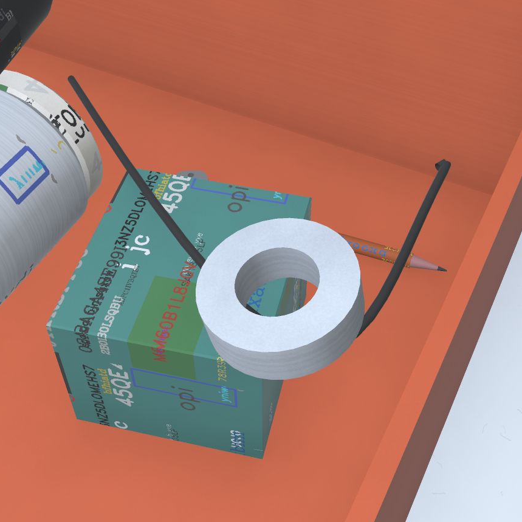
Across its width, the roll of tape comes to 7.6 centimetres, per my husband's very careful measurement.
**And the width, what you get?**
7.6 centimetres

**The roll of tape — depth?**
36.6 centimetres

